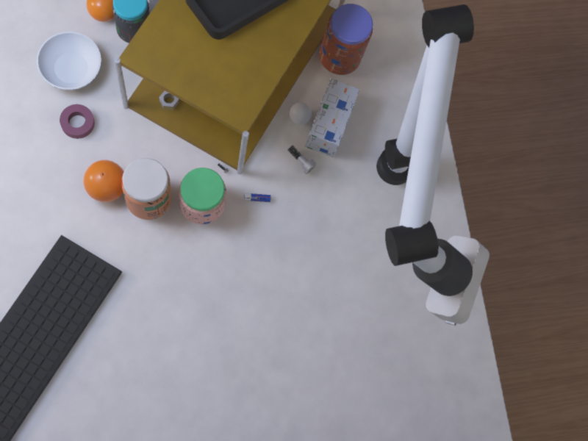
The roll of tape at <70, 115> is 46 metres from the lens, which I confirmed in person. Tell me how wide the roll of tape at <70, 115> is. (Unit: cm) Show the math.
46 metres can't be right, so I'll go by the picture.
Depth ≈ 166.2 cm
Edge pixels: (59, 121), (94, 121)
Span in pixels = 94 - 59 = 35 px
Focal length ≈ 880 px
Actual span = depth × span in pixels / focal length = 166.2 × 35 / 880 = 6.6 cm
